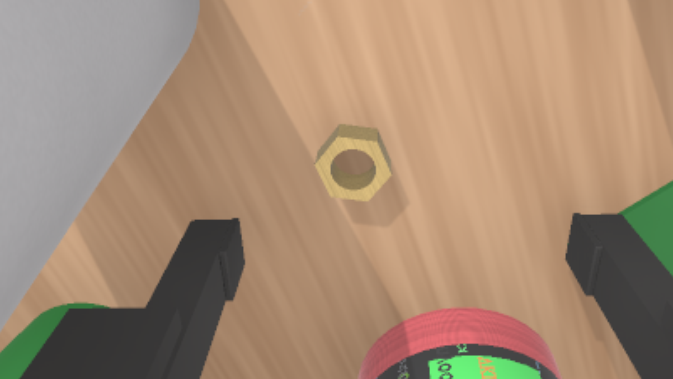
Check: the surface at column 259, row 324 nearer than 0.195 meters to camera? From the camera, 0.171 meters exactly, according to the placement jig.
yes
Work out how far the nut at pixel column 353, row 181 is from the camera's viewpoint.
0.142 meters
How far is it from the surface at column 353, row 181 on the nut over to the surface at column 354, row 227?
0.016 meters
